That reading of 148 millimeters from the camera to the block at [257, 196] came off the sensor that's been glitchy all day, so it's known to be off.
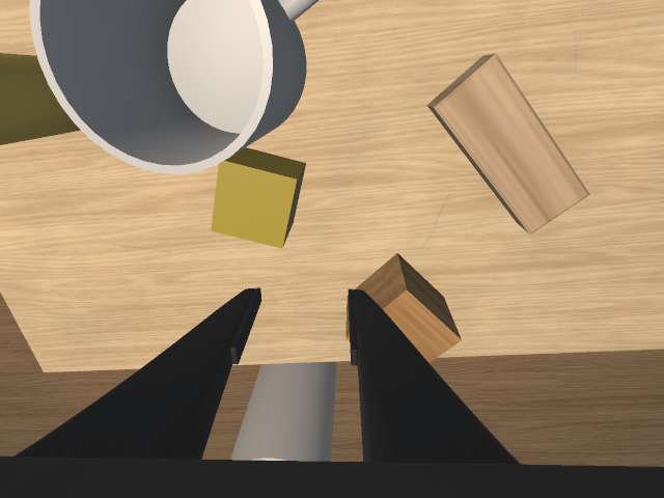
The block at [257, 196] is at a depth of 181 millimeters.
